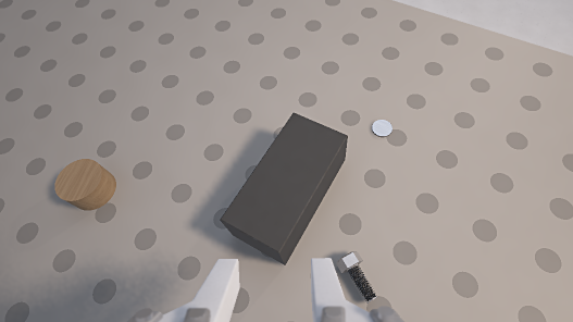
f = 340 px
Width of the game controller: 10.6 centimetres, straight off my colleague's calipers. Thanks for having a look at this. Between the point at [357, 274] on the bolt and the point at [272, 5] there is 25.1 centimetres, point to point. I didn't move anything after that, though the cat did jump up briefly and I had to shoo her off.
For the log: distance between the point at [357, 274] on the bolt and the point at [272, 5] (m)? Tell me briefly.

Using the given value, 0.251 m.

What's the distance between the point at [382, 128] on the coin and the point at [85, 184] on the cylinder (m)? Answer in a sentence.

I get 0.204 m.

